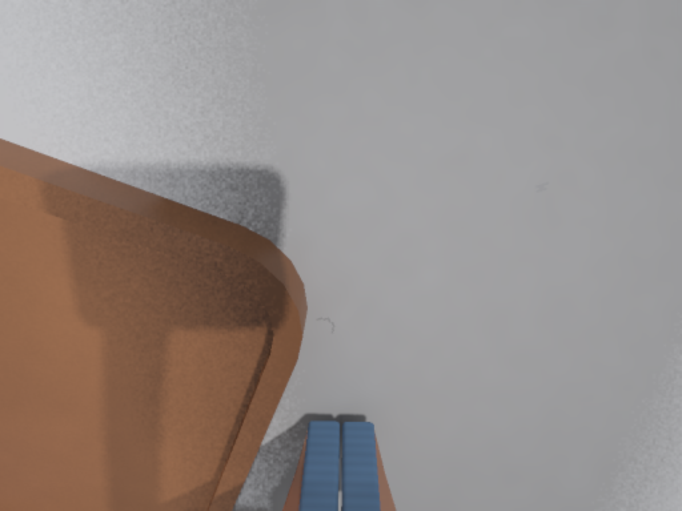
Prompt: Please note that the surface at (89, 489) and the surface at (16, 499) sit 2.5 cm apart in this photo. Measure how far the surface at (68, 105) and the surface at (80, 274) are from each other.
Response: 3.5 cm.

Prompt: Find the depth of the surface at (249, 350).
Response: 9 cm.

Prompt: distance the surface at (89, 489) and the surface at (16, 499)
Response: 2.5 cm.

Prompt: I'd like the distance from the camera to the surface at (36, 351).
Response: 9.1 cm.

